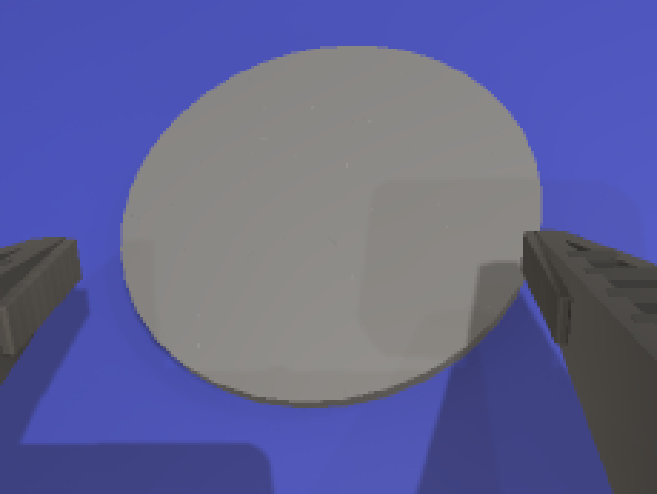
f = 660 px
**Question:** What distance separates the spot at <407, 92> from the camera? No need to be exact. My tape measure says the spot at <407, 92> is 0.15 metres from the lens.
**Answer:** 0.15 metres.

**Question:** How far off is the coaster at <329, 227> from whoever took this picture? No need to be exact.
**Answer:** 0.14 metres.

